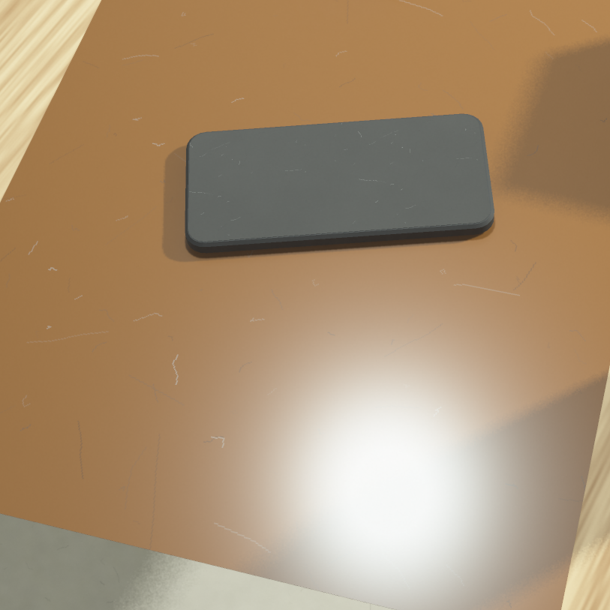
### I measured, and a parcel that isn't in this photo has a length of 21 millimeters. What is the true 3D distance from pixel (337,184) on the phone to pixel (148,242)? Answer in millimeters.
97 millimeters

